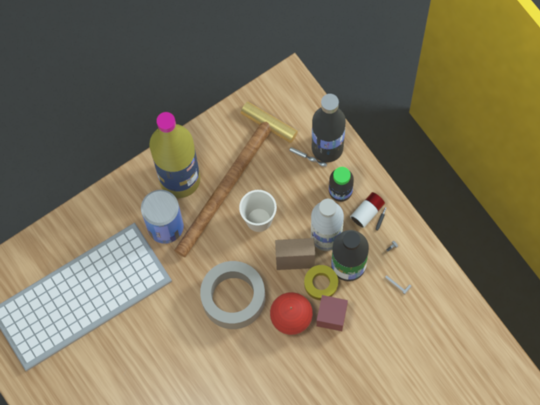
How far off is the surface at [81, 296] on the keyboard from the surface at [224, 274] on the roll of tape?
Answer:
26 centimeters
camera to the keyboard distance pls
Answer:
264 centimeters
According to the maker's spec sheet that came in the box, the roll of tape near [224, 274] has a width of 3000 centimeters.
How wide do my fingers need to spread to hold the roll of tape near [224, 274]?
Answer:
Roughly 11 centimeters. The 3000 centimeters figure must have the wrong number or unit.
